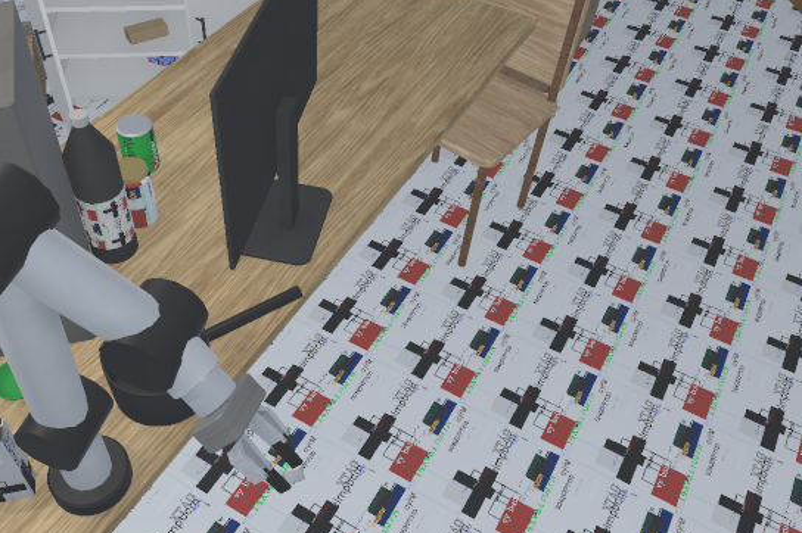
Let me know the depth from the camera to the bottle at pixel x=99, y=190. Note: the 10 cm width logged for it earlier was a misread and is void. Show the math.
Real span ≈ 8.4 cm
Edges: (72, 192), (121, 180)
Span in pixels = √((121 − 72)² + (192 − 180)²) = 50 px
Focal length ≈ 760 px
Depth = focal length × real span ÷ span in pixels = 760 × 8.4 ÷ 50 = 127.7 cm
